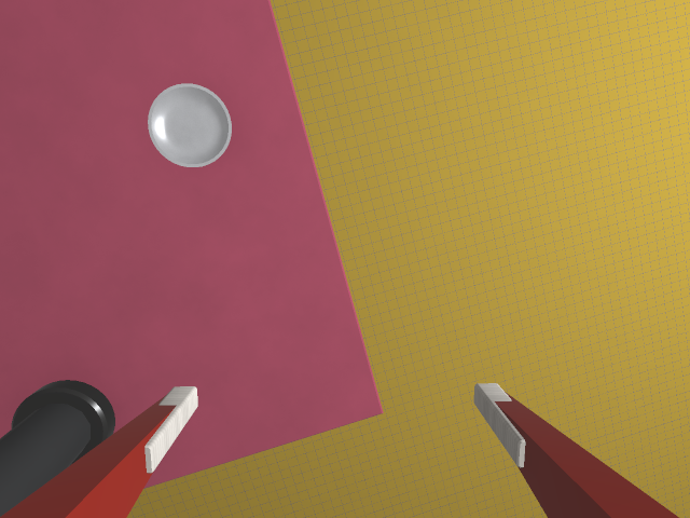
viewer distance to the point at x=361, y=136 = 101.5 cm
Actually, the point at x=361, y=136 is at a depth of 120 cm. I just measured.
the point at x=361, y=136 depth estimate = 120 cm
